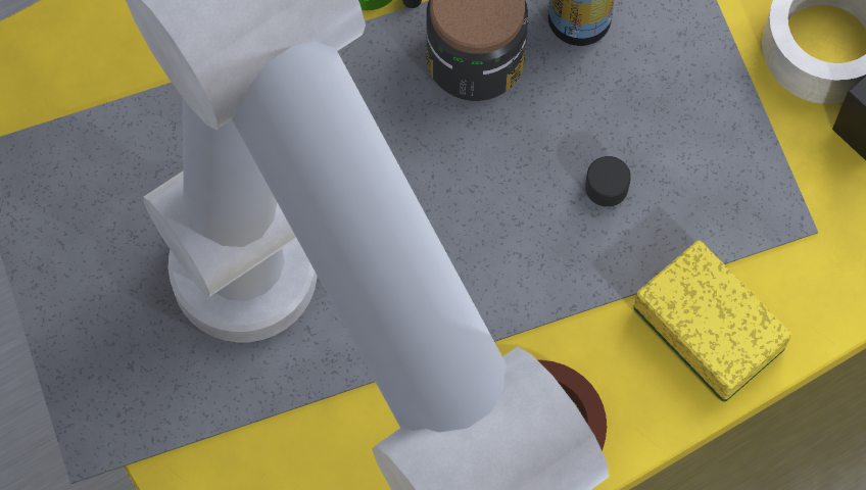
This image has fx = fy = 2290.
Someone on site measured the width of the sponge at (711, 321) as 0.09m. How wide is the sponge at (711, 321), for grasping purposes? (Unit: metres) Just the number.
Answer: 0.09
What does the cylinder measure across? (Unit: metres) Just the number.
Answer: 0.04
